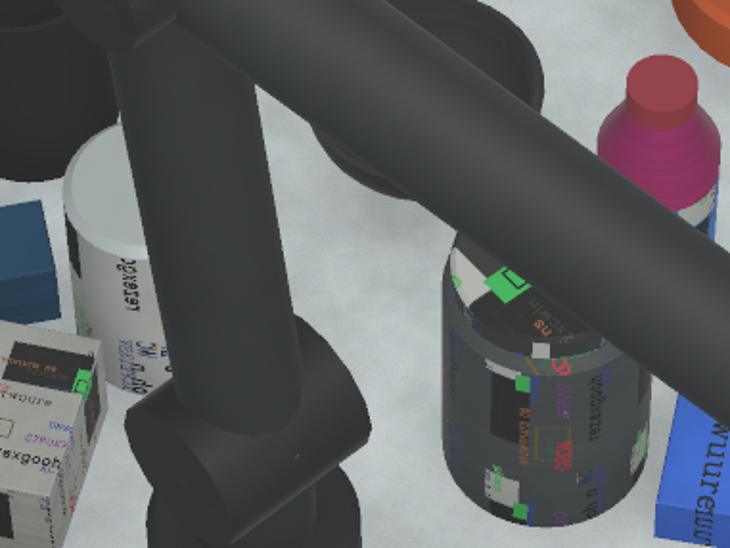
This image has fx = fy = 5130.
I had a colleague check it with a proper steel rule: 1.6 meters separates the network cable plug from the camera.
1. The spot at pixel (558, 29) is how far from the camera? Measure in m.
2.33 meters
